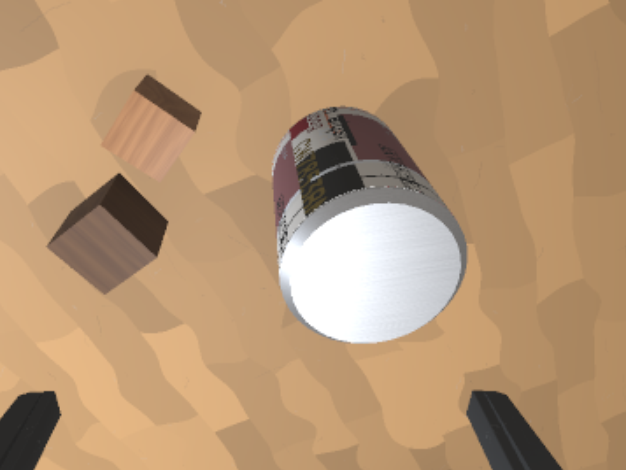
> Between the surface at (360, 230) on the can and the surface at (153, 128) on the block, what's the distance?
The 3D distance between the surface at (360, 230) on the can and the surface at (153, 128) on the block comes to 116 millimetres.
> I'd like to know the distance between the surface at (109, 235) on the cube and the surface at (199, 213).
A string stretched from the surface at (109, 235) on the cube to the surface at (199, 213) would measure 58 millimetres.
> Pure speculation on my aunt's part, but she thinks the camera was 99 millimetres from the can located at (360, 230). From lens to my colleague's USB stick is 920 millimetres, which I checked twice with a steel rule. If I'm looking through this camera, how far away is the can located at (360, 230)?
The camera sees the can located at (360, 230) at a depth of 178 millimetres.
